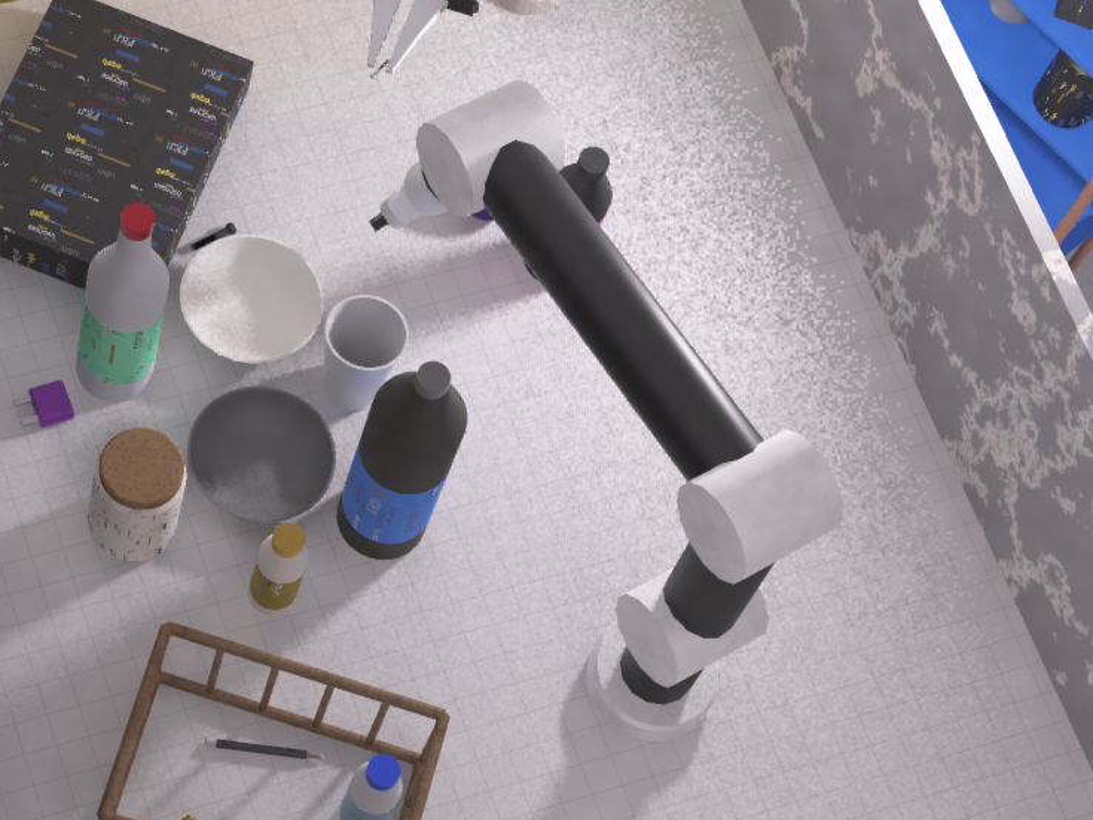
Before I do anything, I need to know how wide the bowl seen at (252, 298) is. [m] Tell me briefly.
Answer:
The bowl seen at (252, 298) measures 0.14 meters across.
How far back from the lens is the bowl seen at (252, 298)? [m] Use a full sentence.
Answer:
Measured from the camera, the bowl seen at (252, 298) is 2.97 meters away.
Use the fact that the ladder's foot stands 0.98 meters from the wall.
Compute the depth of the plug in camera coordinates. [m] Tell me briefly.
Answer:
The plug is at a depth of 2.88 meters.
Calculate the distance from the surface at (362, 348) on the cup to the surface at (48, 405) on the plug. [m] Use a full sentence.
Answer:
The distance from the surface at (362, 348) on the cup to the surface at (48, 405) on the plug is 0.32 meters.
